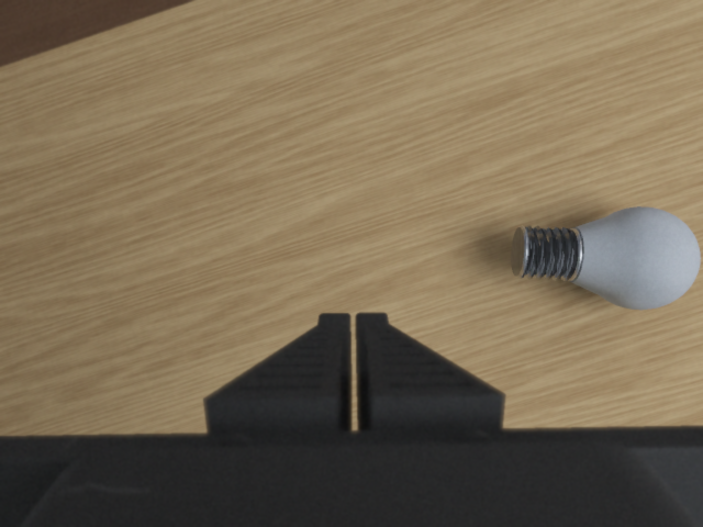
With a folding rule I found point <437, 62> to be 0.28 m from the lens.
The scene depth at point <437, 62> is 0.28 m.
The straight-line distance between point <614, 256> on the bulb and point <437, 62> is 0.14 m.
